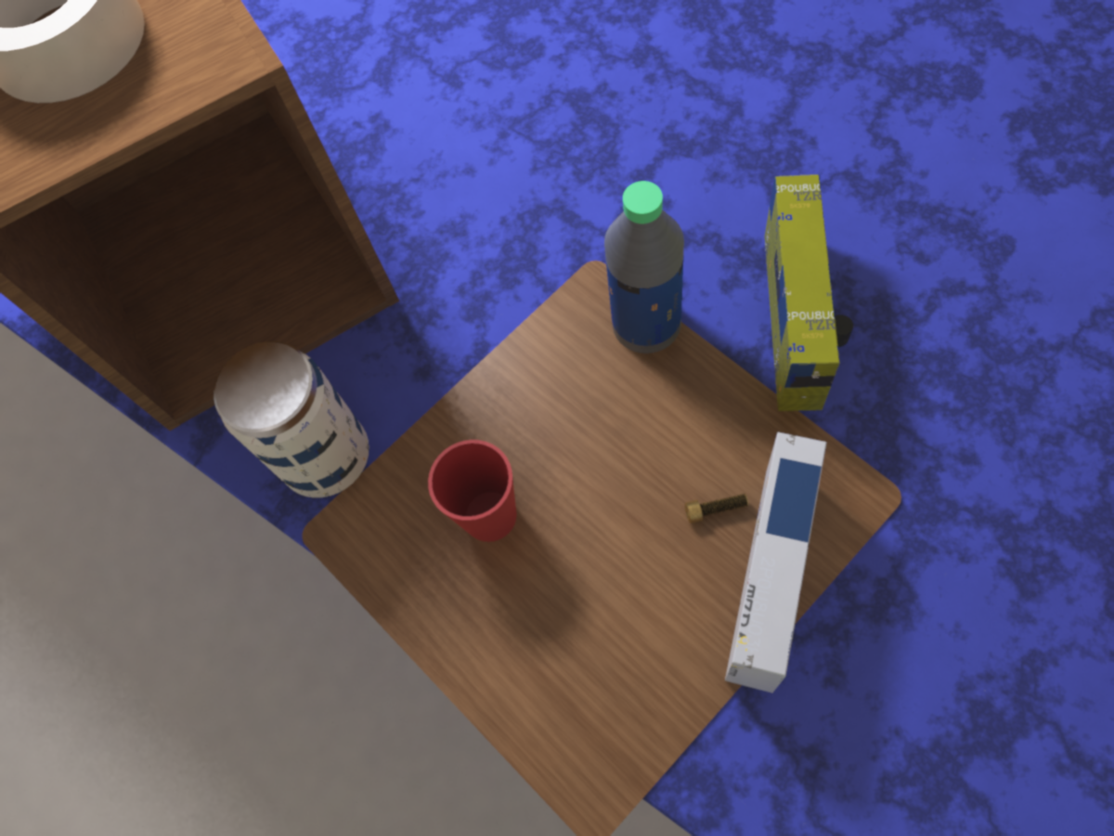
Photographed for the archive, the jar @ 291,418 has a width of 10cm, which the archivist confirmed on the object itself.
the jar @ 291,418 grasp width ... 10cm
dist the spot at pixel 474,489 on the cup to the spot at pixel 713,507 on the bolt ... 25cm
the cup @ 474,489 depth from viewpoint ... 101cm
